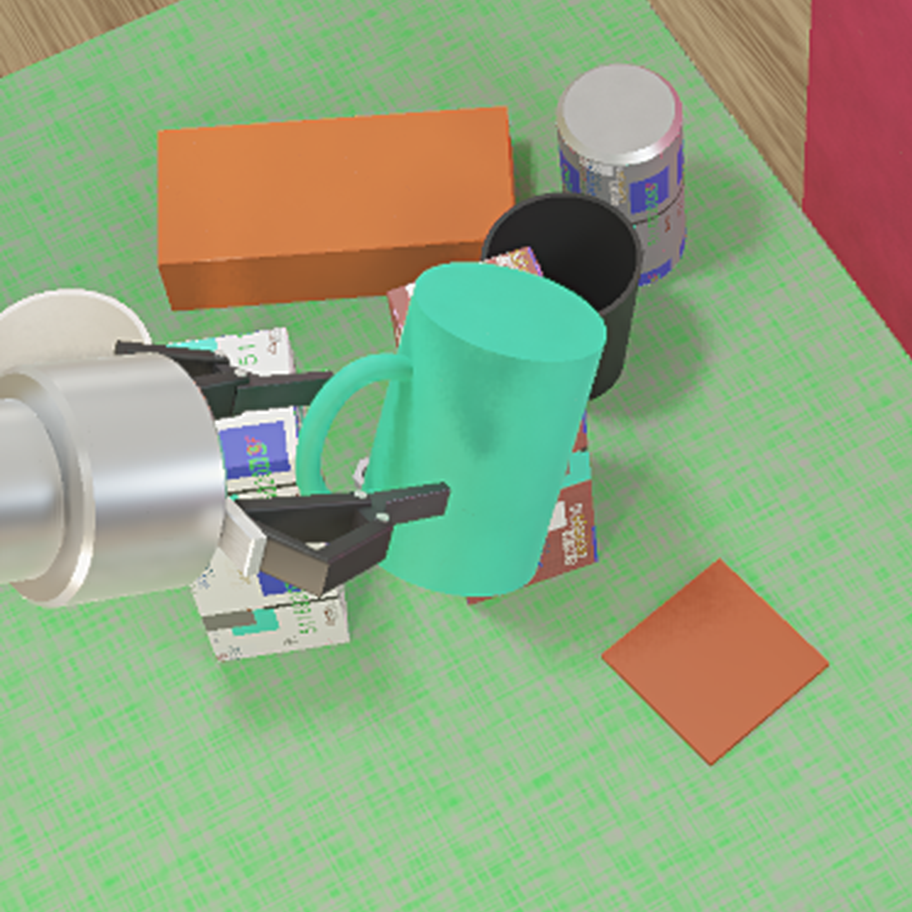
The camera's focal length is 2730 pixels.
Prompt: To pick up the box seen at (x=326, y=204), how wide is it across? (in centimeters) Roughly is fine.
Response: About 10 centimeters.

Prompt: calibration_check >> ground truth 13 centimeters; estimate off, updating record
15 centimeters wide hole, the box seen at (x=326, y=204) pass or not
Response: Yes.

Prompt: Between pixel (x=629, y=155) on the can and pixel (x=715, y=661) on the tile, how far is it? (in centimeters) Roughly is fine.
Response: About 35 centimeters.

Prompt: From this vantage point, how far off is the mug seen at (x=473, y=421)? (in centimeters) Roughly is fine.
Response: About 133 centimeters.

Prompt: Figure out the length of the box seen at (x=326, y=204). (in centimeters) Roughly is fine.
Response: About 25 centimeters.

